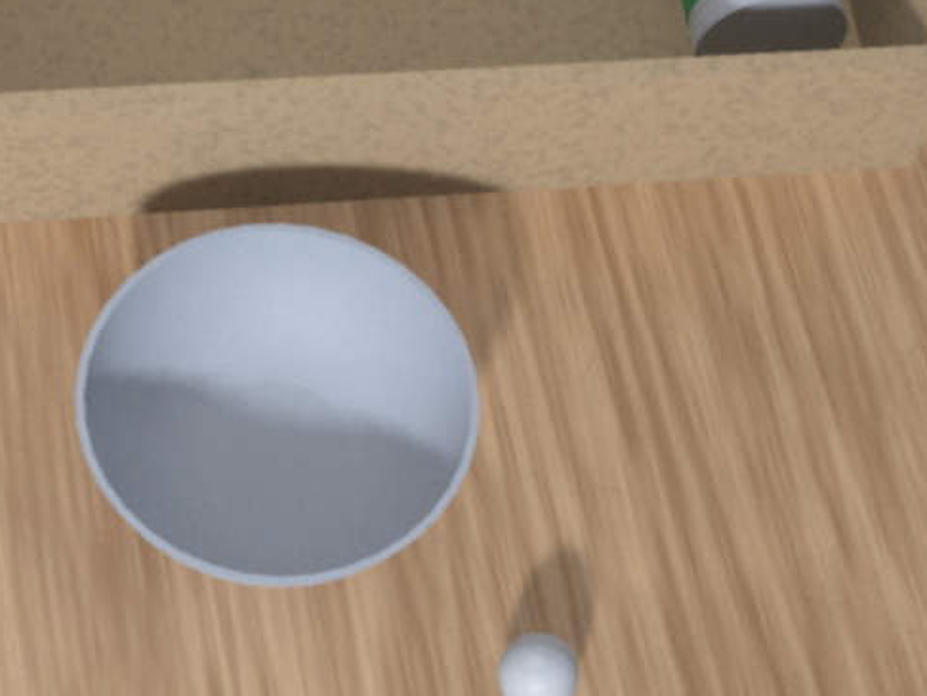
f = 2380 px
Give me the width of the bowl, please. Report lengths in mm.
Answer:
141 millimeters
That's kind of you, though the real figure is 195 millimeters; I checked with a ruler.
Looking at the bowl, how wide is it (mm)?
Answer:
195 millimeters
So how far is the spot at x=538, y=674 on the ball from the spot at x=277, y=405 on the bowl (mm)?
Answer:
202 millimeters
